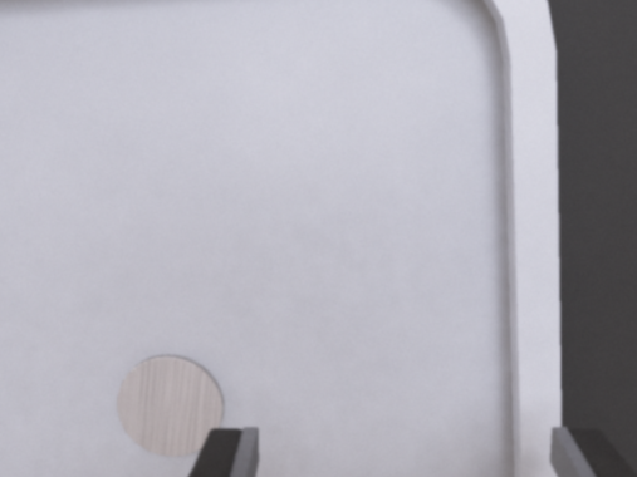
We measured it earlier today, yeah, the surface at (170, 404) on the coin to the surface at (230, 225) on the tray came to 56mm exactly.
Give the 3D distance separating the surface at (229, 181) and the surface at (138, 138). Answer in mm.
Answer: 27mm
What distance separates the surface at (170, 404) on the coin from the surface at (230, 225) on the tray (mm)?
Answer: 56mm
